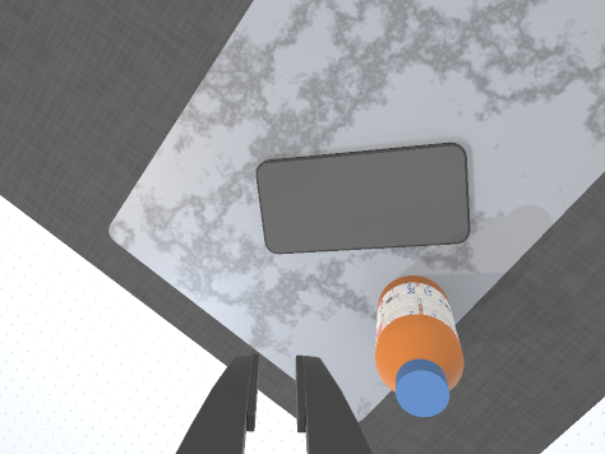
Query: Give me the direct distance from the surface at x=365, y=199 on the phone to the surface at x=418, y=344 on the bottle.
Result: ~11.8 cm
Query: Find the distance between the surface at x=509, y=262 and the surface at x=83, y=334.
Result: Looks like 140 cm.
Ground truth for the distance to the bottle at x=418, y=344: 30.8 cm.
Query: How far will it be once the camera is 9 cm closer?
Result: That would be 21.8 cm.
